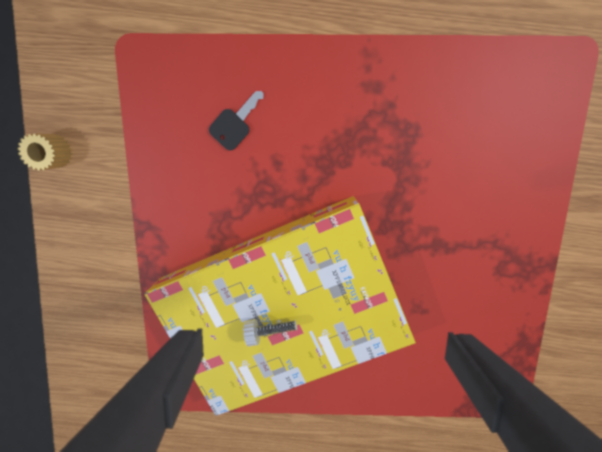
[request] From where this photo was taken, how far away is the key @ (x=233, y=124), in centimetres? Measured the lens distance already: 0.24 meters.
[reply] 24 cm
